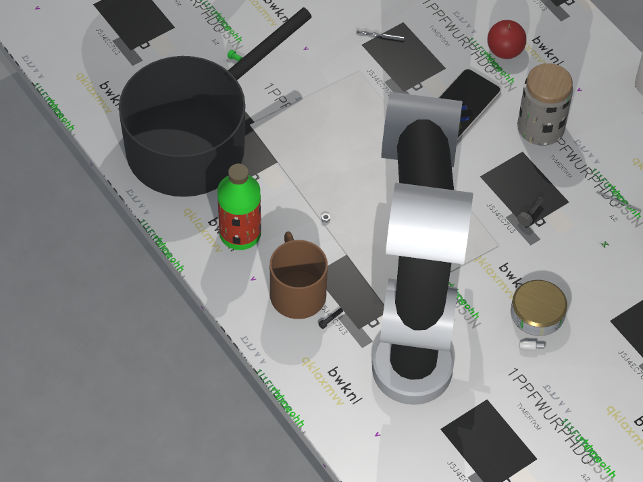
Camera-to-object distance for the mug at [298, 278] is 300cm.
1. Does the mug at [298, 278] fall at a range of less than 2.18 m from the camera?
No
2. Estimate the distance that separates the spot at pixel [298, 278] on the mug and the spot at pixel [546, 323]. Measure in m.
0.4 m
